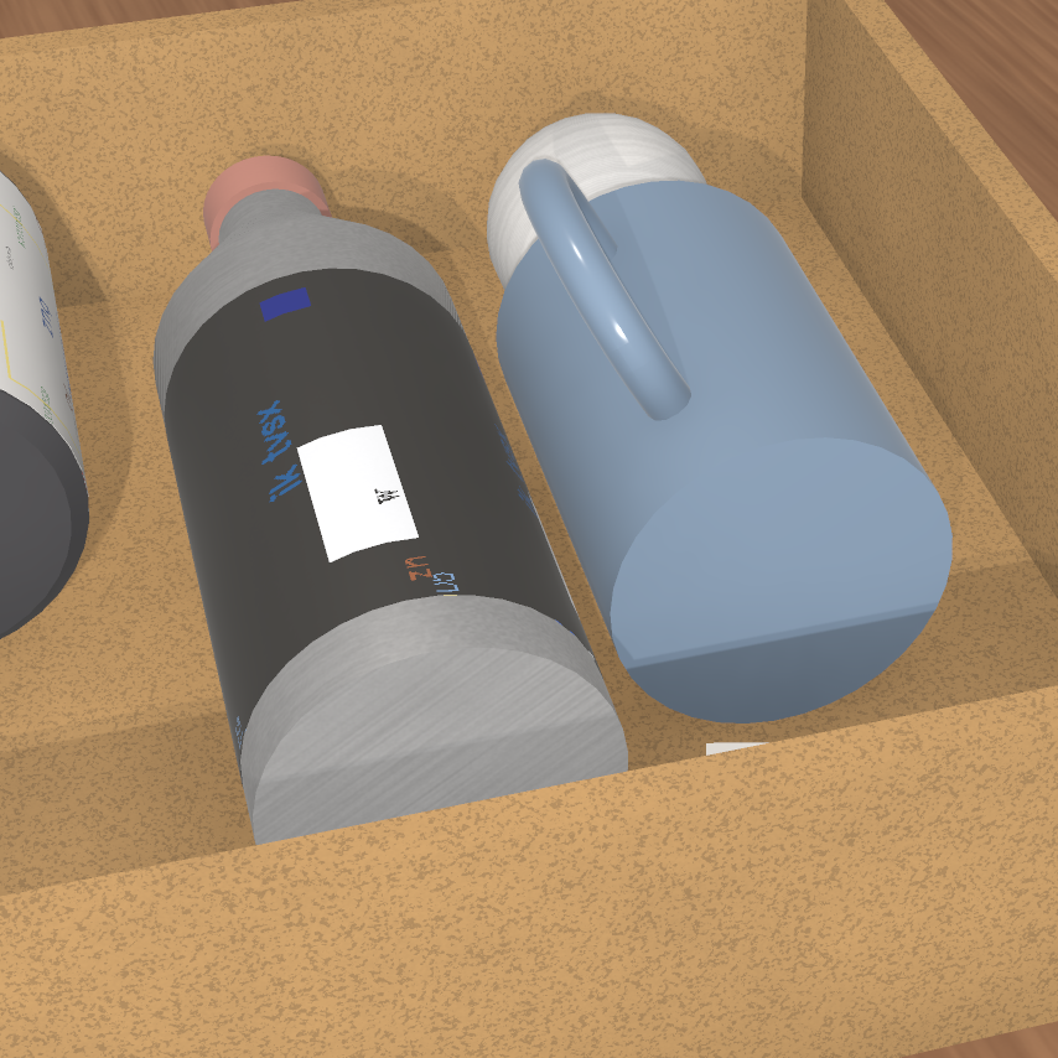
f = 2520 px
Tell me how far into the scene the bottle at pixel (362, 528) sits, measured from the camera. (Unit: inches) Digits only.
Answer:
18.3
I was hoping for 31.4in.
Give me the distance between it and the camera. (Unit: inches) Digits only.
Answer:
18.3
